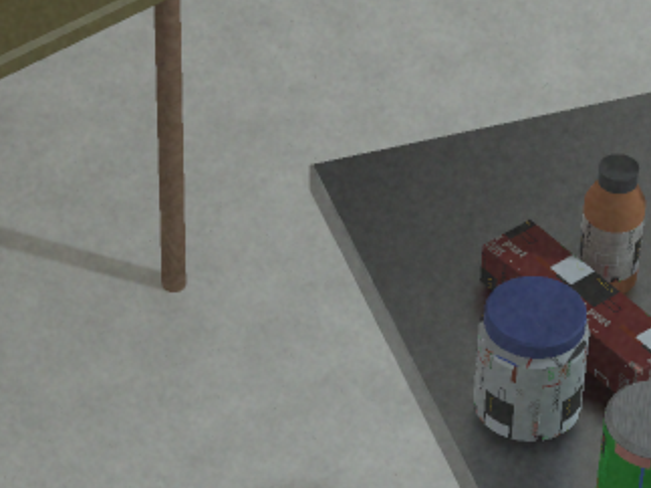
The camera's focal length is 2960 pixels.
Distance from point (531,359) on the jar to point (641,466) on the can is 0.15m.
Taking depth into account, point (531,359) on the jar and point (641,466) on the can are 0.15m apart.
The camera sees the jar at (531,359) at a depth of 2.36m.
